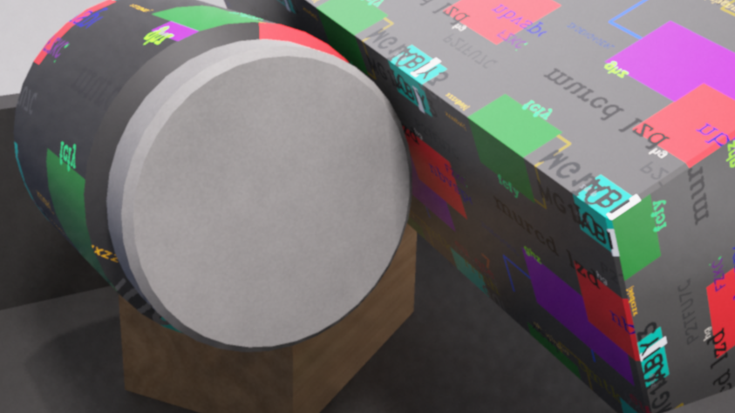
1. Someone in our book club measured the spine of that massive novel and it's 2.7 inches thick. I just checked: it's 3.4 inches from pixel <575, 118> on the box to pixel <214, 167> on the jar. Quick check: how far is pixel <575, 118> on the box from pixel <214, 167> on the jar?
3.4 inches
